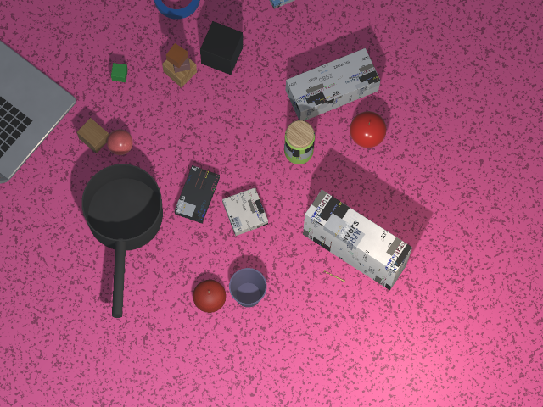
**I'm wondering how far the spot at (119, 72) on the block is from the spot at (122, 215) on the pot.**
Approximately 1 ft

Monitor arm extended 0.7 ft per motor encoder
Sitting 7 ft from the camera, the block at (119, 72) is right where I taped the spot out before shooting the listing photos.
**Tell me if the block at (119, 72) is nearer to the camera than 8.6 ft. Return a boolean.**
True

